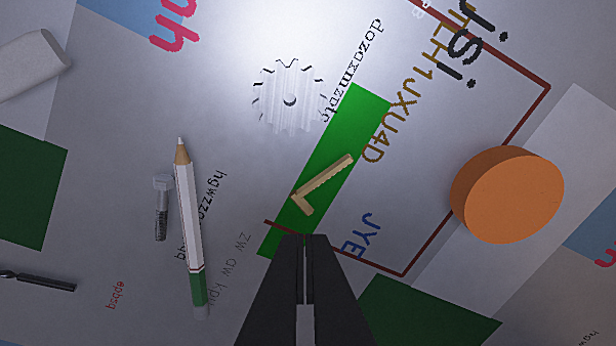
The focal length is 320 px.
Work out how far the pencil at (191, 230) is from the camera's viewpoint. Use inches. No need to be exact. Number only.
7

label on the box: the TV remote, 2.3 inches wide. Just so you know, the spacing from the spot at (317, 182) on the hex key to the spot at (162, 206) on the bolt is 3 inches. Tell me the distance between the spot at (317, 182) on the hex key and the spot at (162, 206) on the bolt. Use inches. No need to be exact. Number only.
3

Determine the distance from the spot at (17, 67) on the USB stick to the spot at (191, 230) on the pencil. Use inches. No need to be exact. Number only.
4

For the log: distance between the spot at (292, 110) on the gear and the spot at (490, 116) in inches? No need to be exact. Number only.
4

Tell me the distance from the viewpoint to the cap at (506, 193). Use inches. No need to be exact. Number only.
6

